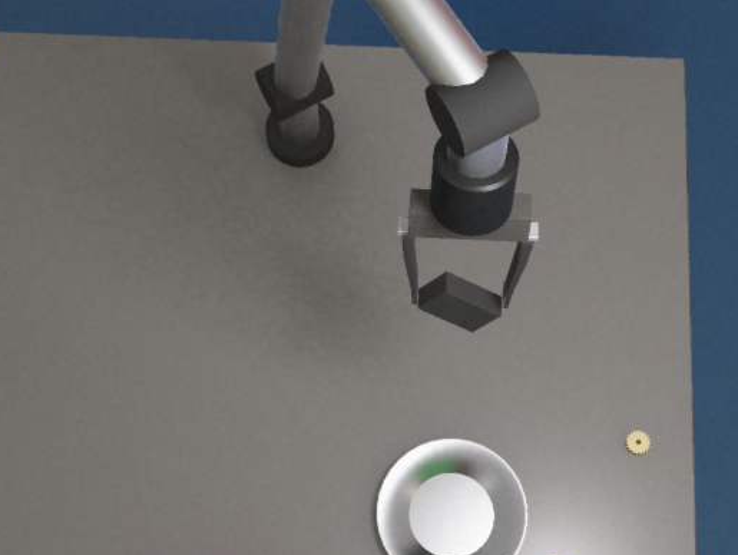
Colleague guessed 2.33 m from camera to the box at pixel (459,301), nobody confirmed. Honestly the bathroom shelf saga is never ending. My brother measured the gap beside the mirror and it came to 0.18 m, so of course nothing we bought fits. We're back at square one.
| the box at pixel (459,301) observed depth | 1.53 m |
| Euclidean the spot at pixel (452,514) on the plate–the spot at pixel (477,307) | 0.4 m |
